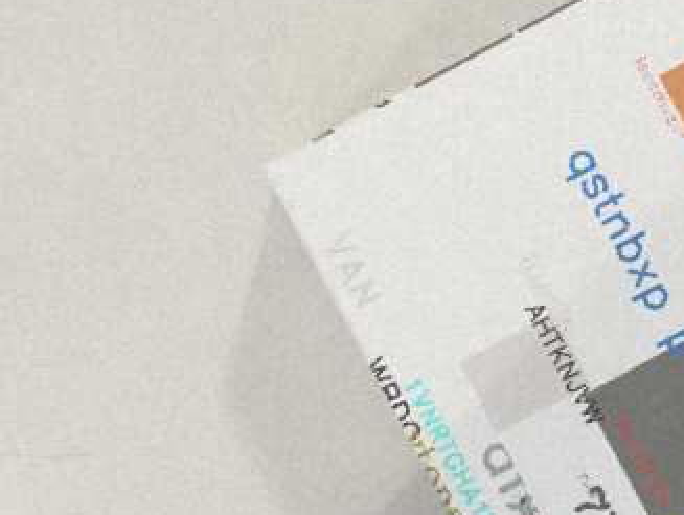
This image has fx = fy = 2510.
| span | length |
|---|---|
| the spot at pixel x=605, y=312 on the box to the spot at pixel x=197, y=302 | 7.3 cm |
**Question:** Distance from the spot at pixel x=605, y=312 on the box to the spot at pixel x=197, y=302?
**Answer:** 7.3 cm

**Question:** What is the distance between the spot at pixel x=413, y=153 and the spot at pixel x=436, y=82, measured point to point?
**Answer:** 1.2 cm

